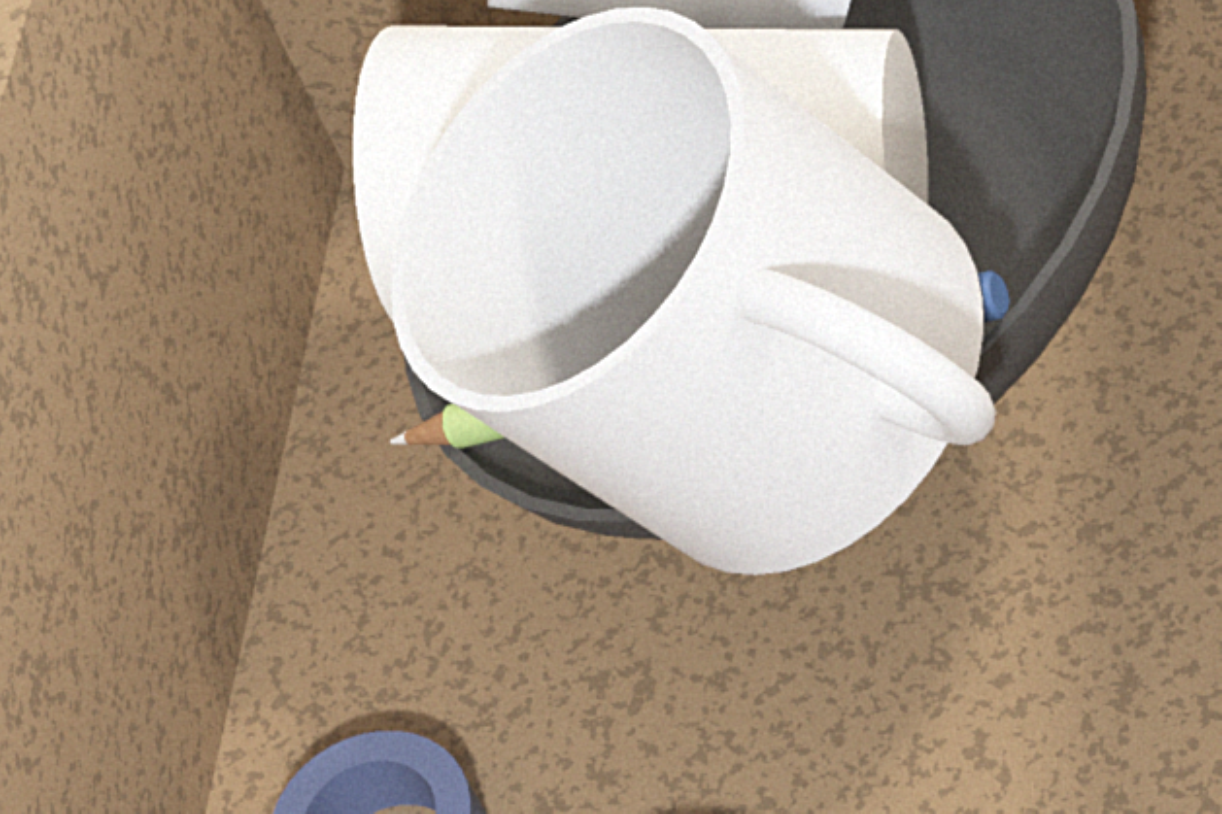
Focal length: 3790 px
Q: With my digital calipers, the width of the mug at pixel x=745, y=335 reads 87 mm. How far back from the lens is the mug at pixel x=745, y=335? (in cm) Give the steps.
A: True size ≈ 8.7 cm (your figure)
Endpoints: (455, 121), (916, 483)
Apparent size = √((916 - 455)² + (483 - 121)²) = 586 px
Depth = focal length × true size / apparent size = 3790 × 8.7 / 586 = 56.3 cm
